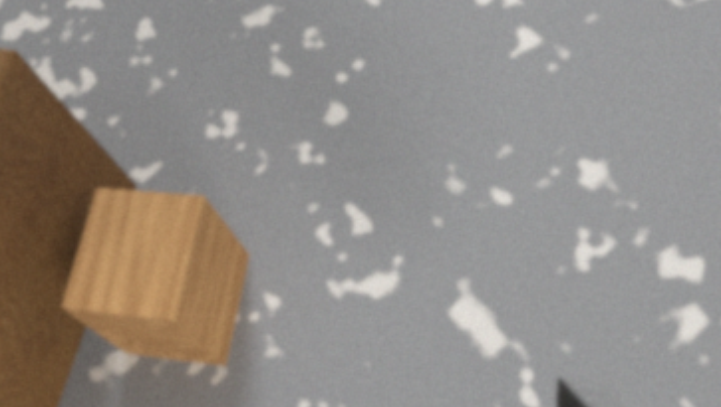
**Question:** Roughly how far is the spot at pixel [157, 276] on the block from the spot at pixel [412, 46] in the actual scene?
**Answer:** It's about 8.9 centimetres.

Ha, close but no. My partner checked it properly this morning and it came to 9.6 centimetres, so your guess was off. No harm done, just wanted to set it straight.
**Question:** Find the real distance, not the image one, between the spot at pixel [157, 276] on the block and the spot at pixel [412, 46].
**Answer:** Straight line: 9.6 centimetres.

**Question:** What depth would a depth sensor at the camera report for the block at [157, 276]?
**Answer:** That's 20 centimetres.

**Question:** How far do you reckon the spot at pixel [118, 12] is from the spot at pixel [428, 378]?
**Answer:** It comes to 14.2 centimetres.

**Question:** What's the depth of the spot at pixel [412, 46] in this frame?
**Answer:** The depth is 25.4 centimetres.

